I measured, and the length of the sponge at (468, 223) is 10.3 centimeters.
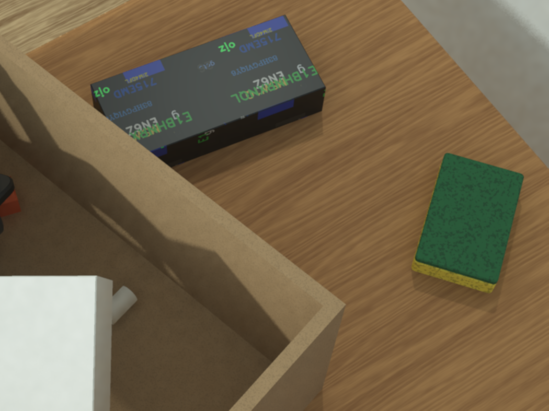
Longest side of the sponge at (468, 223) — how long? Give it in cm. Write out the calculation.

Actual span = 10.3 cm (your figure)
Answer: 10.3 cm
